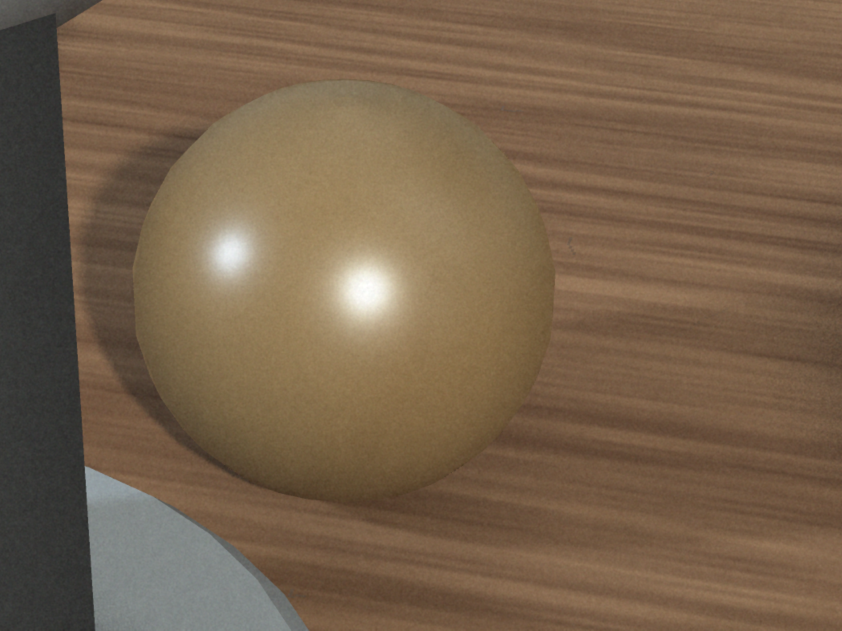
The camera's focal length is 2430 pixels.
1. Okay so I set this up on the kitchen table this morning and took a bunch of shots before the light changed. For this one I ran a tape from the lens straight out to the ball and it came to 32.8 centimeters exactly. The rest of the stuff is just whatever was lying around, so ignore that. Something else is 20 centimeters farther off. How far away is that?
52.8 centimeters
